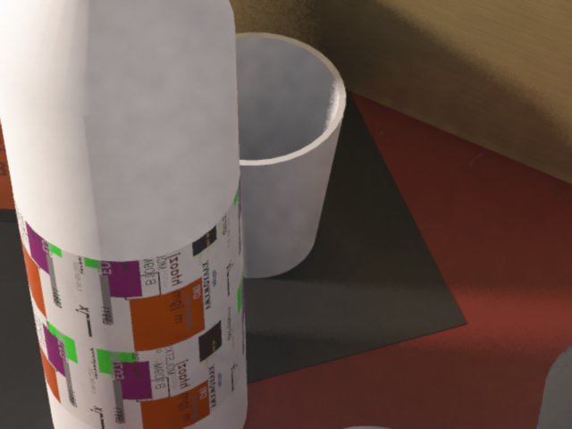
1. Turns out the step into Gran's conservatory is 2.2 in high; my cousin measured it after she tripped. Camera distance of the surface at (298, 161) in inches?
It's roughly 31.8 in from the lens.
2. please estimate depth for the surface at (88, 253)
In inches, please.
It's 26.9 in away.
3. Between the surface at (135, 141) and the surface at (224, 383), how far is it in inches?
I get 6.7 in.
